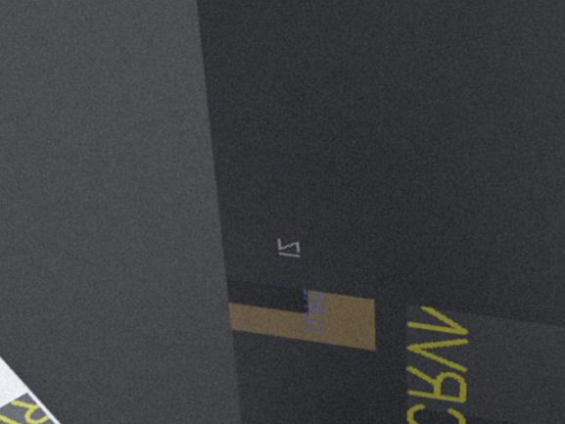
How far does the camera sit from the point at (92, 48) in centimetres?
The depth is 44.7 cm.
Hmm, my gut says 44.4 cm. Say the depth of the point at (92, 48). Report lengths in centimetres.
Somewhere near 44.7 cm.
